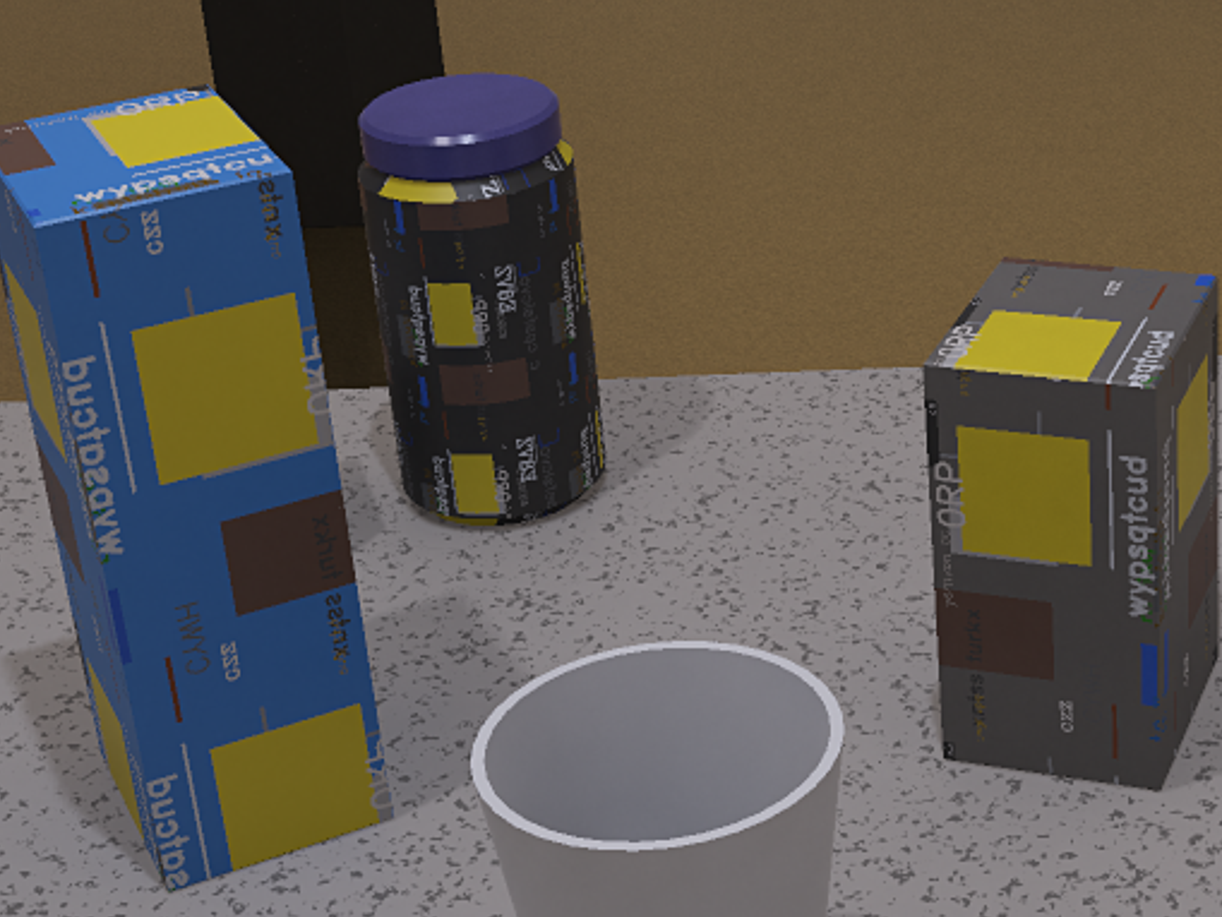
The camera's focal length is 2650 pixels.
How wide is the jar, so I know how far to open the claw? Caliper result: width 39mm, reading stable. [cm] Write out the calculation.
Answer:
Real span ≈ 3.9 cm (from the question)
There's nothing to calculate: the width is 3.9 cm.
